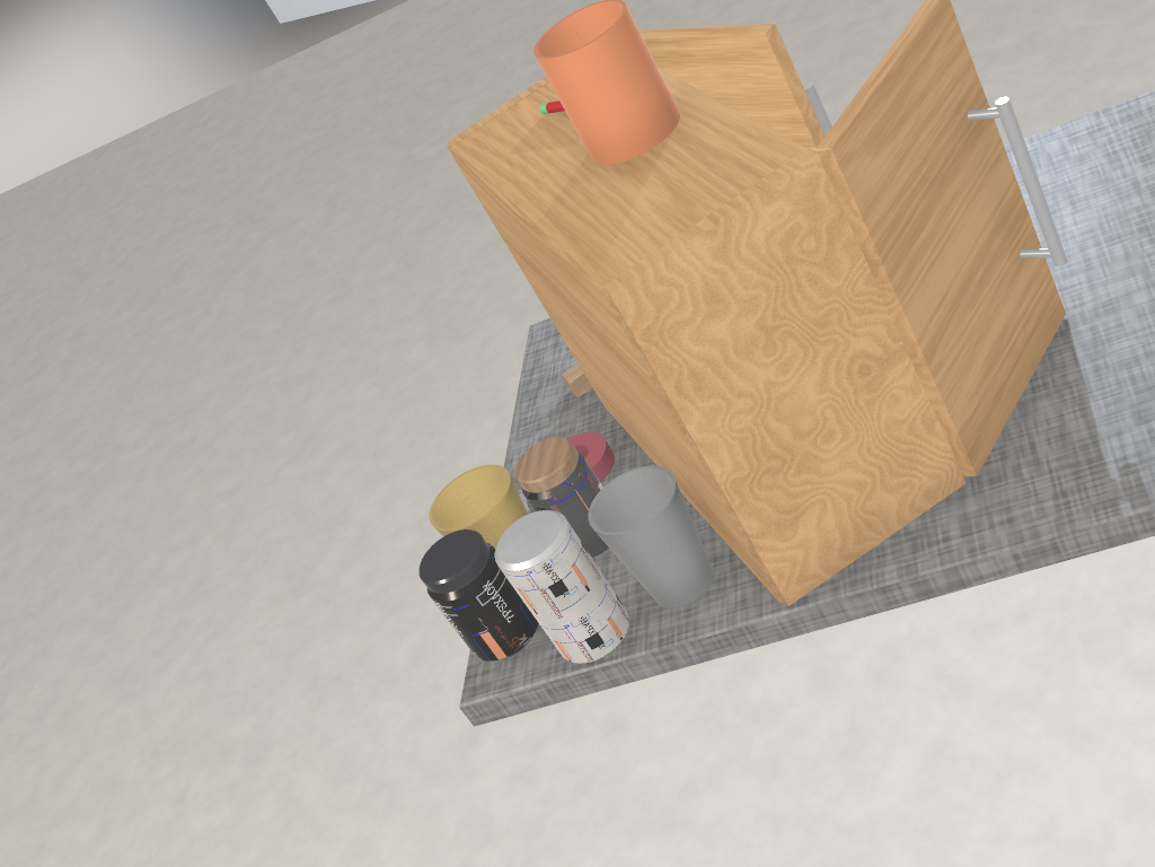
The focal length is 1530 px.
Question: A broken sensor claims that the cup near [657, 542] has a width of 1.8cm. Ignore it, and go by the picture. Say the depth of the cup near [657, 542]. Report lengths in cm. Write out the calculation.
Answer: Physical size ≈ 6.6 cm
Opposite edges: (618, 557), (692, 520)
Size in the image = sqrt((692 - 618)^2 + (557 - 520)^2) = 83 px
Distance from the camera = focal length * physical size / size in the image = 1530 * 6.6 / 83 = 121.7 cm
